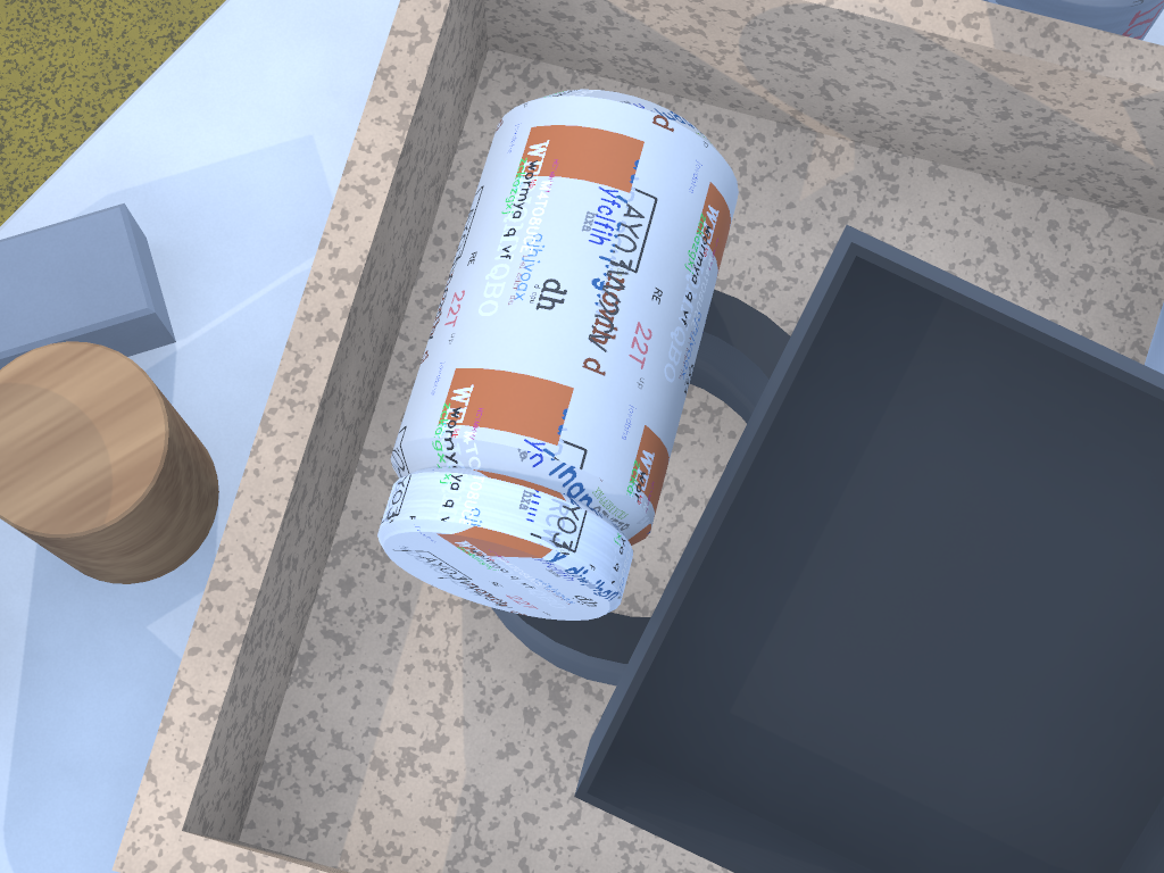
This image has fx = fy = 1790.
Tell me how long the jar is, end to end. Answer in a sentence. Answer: Along its longest axis, the jar measures 12.1 centimetres.
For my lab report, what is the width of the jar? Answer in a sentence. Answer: The jar measures 5.9 centimetres across.
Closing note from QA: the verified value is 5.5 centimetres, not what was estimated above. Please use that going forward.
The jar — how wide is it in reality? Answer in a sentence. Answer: In reality, the jar is 5.5 centimetres wide.
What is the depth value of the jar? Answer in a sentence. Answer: Seen from the camera, the jar lies at a depth of 35.7 centimetres.
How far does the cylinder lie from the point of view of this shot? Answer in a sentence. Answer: Relative to the camera, the cylinder sits at a depth of 40 centimetres.
